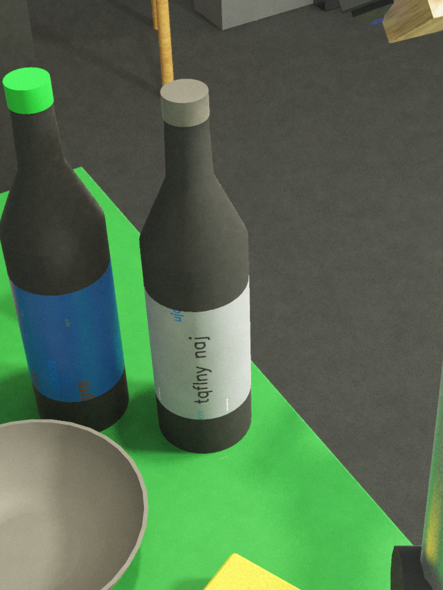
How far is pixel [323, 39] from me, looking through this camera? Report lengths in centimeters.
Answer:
262.7 cm.
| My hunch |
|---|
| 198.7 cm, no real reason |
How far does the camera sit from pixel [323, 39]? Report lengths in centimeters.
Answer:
262.7 cm.
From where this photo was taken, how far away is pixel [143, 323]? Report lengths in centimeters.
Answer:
91 cm.
